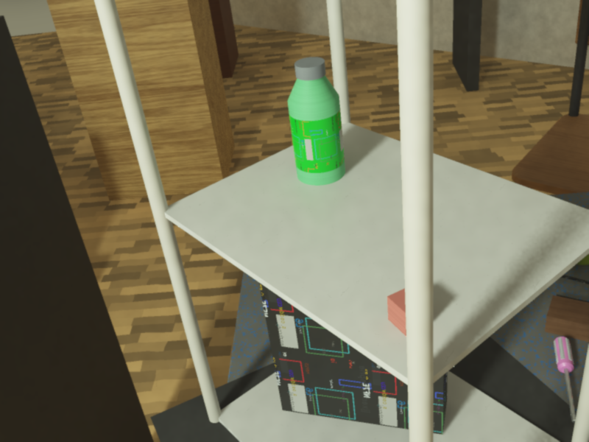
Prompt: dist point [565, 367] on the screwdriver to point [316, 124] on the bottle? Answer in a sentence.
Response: I get 47.9 centimeters.

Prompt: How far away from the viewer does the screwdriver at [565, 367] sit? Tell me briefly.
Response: 85.4 centimeters from the camera.

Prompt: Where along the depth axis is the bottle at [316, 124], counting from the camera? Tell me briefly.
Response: Somewhere near 65.9 centimeters.

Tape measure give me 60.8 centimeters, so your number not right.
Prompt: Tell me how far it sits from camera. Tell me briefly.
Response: Depth: 60.8 centimeters.

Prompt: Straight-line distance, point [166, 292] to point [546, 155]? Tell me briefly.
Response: 115.2 centimeters

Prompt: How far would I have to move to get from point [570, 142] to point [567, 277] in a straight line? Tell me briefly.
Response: Straight line: 80.8 centimeters.

